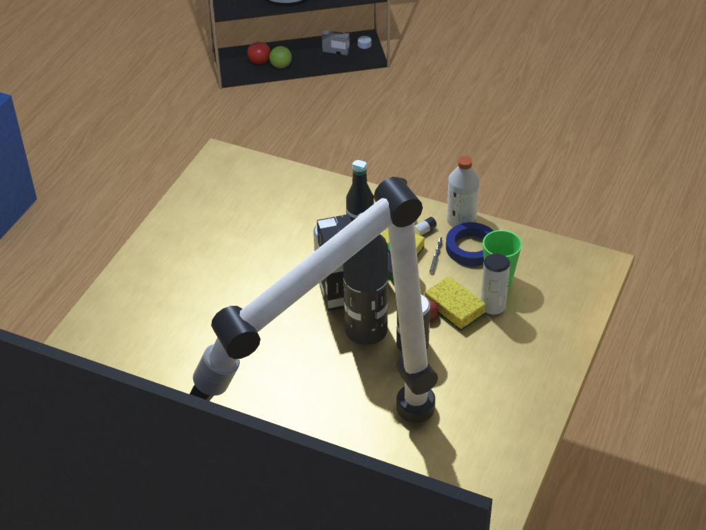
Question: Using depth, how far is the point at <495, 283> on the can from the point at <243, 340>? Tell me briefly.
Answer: I'd say 78 cm.

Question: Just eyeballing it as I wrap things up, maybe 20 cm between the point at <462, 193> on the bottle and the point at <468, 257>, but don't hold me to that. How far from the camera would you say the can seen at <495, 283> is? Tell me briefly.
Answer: Close to 262 cm.

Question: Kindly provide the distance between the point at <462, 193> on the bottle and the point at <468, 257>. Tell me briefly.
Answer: It's about 14 cm.

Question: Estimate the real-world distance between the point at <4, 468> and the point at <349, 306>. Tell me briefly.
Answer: My estimate is 73 cm.

